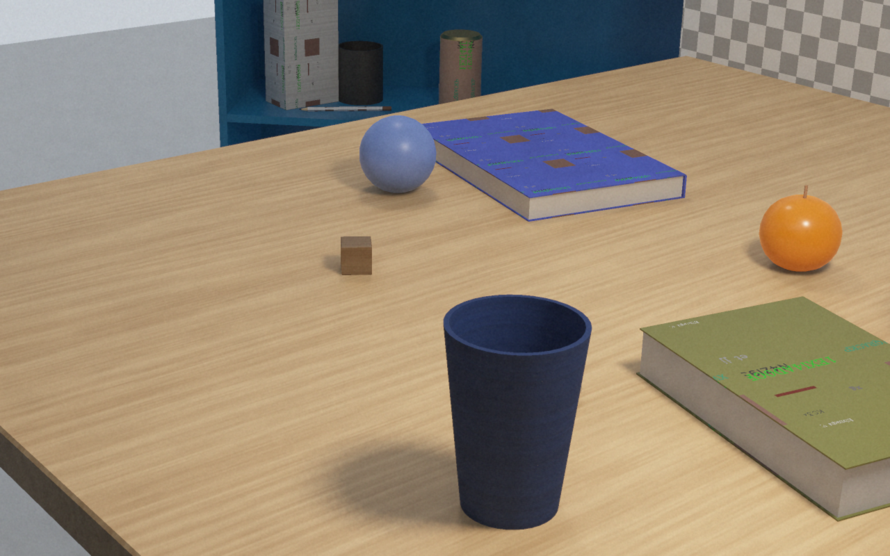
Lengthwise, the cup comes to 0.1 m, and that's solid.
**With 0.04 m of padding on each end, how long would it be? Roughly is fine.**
It works out to 0.18 m.

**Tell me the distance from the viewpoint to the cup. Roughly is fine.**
0.57 m.

